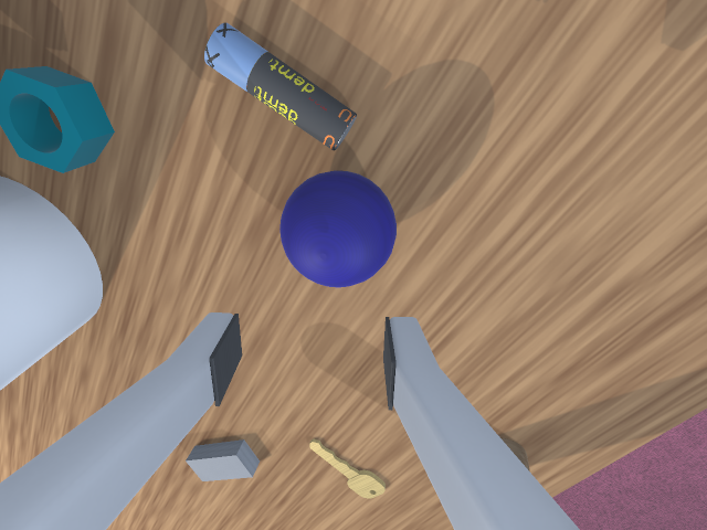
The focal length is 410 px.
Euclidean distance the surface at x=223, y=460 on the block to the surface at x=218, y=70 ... 21.2 cm.
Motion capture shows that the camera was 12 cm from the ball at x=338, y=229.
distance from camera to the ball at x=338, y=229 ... 12 cm.
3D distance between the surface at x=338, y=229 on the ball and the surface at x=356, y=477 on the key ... 17.3 cm.
